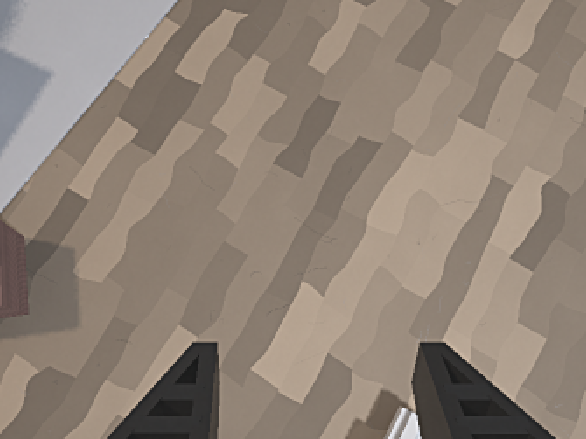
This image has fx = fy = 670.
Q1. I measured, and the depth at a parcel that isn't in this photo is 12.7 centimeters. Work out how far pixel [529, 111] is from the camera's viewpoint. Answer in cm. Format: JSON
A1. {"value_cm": 30.9}

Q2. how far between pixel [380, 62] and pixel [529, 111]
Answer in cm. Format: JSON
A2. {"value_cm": 7}

